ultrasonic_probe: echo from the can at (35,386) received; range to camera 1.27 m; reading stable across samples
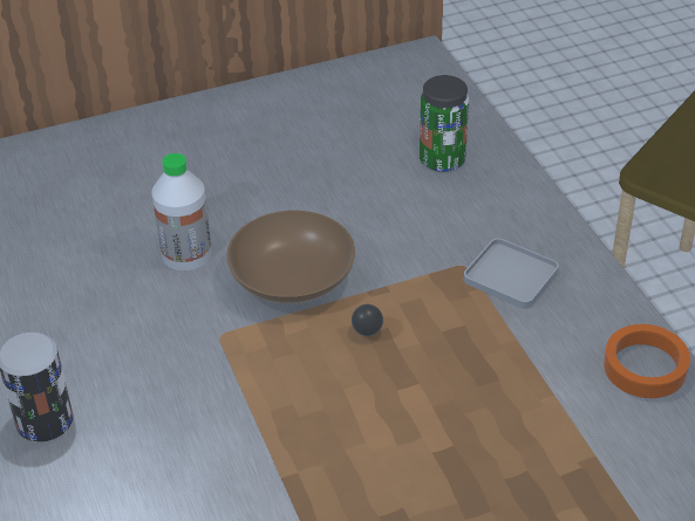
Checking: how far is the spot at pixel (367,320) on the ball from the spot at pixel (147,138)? 0.45 m
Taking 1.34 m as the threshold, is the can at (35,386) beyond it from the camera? No
